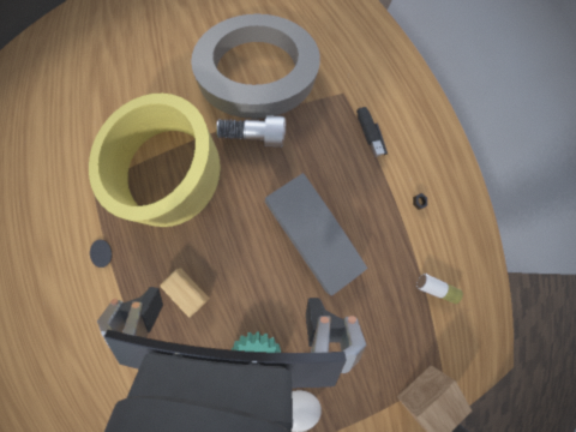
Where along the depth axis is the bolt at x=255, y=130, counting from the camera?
around 0.192 meters
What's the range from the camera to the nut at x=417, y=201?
around 0.213 meters
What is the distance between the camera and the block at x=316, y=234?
around 0.188 meters
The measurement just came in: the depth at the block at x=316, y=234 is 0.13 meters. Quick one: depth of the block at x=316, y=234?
0.13 meters
